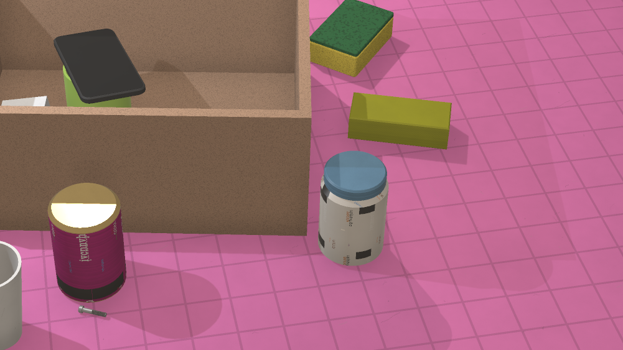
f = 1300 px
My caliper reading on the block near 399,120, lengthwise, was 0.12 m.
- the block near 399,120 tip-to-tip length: 0.12 m
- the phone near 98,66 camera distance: 1.55 m
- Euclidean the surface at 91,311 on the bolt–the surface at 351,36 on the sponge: 0.54 m
